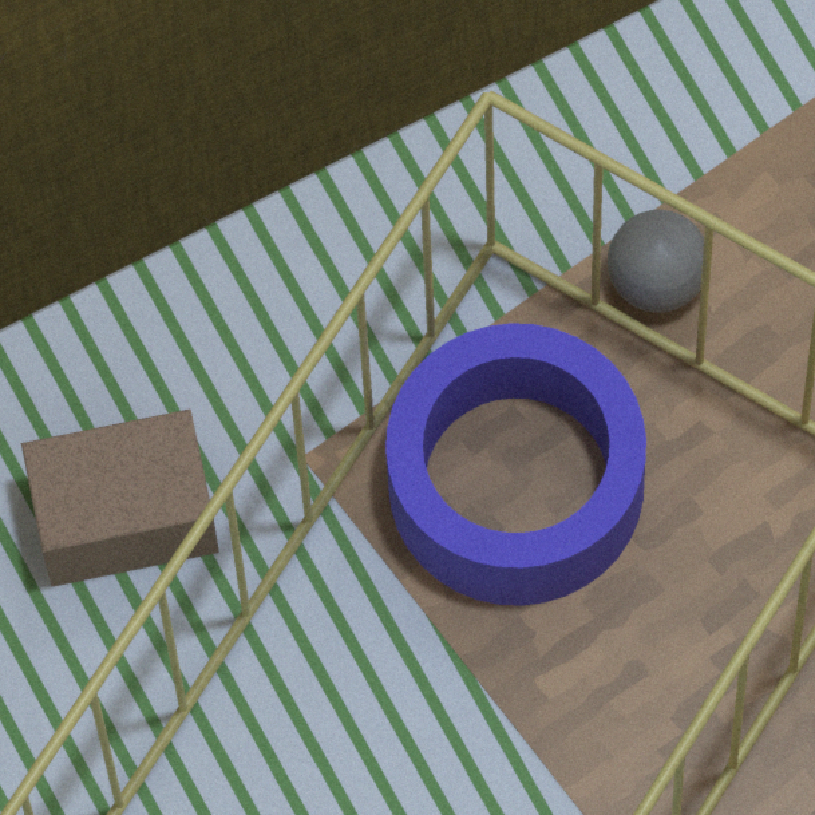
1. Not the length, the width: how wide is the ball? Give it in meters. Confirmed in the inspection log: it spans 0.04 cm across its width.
That 0.04 cm doesn't fit this picture. I'd estimate 0.04 m.
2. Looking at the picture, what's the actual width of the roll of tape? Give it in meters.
0.1 m.
